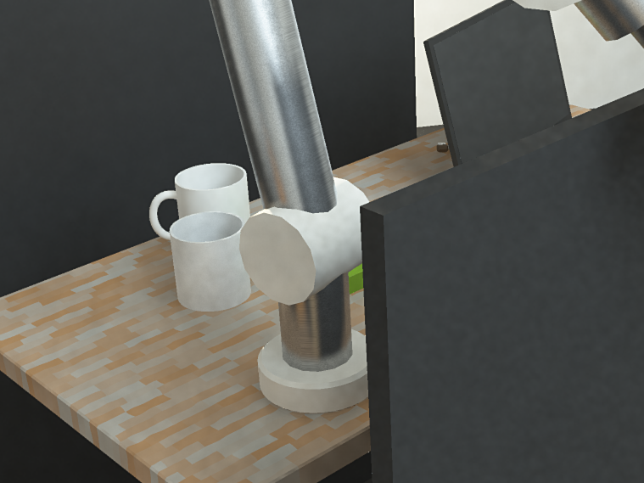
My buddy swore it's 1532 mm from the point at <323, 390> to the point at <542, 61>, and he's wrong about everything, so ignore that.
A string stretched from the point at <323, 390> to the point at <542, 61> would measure 822 mm.
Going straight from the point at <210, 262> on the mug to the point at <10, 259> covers 534 mm.
